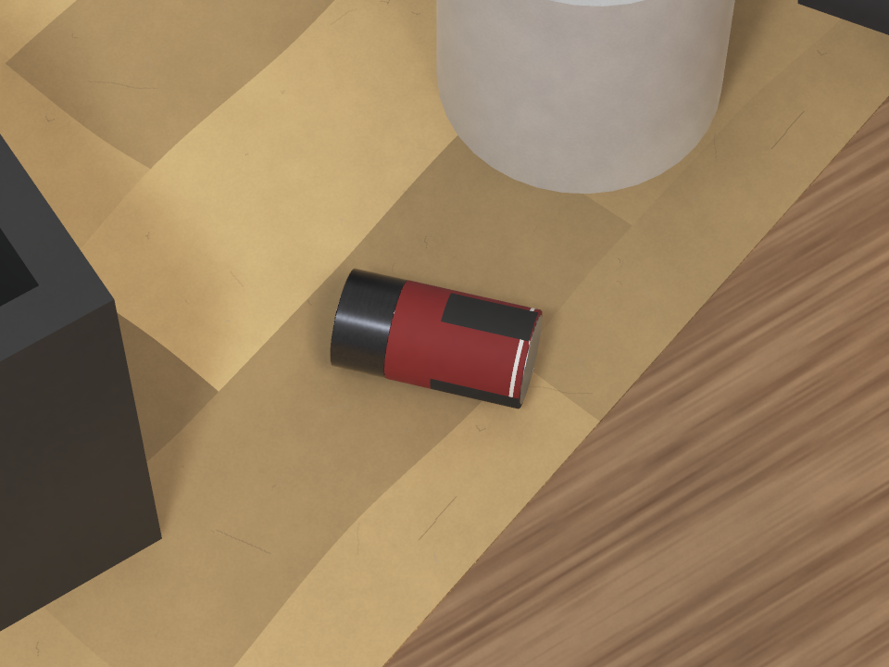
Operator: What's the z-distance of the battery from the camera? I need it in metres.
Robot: 0.723 m
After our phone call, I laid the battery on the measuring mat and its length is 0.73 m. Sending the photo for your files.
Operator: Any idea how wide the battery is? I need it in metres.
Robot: 0.025 m
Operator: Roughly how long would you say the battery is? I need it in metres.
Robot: I think there's been a mix-up: it looks like 0.052 m, not 0.73 m.
